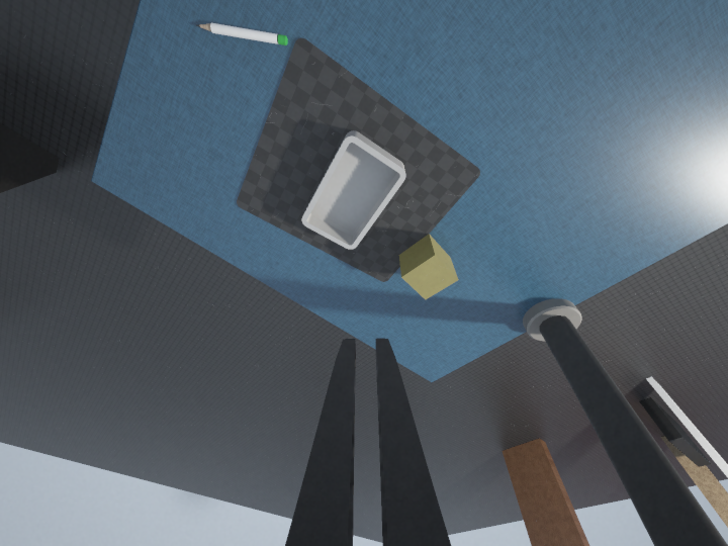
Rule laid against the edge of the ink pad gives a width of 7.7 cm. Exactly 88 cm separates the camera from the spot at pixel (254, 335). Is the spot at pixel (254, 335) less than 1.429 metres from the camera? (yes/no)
yes
